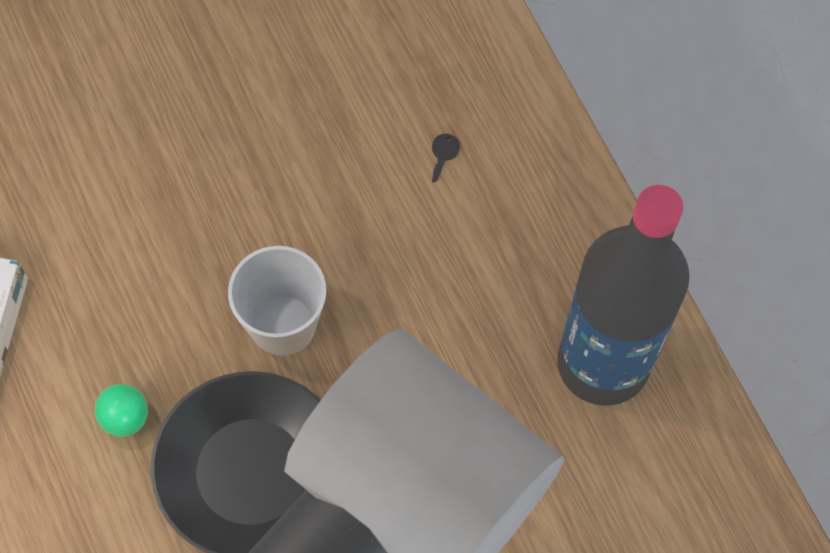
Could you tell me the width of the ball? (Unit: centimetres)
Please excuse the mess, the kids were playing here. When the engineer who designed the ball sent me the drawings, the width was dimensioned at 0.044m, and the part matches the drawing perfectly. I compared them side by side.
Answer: 4.4 centimeters
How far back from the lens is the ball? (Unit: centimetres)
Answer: 139.3 centimeters
